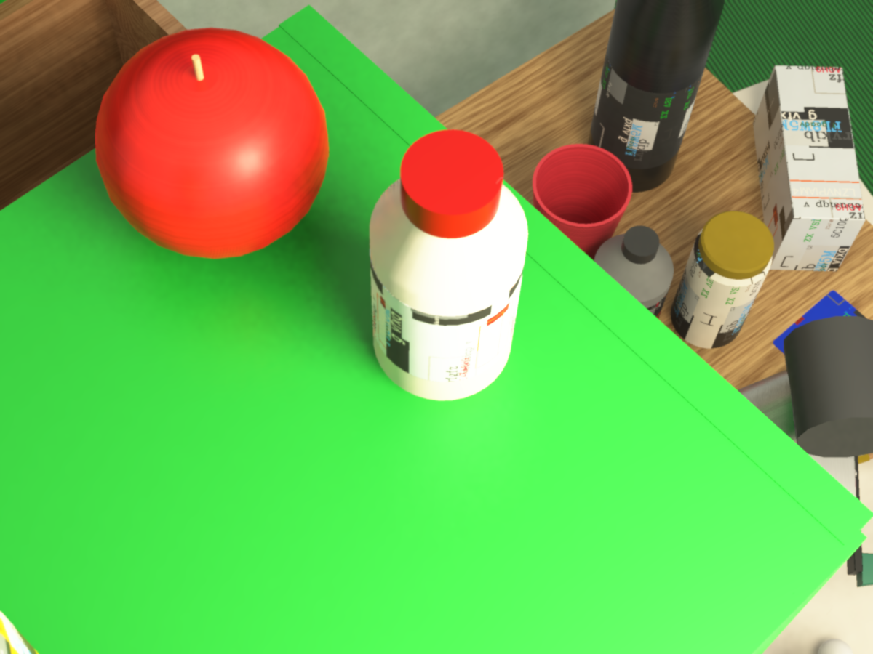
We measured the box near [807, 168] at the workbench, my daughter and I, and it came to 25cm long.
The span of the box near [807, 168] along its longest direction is 25cm.
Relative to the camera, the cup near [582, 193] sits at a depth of 162.1cm.
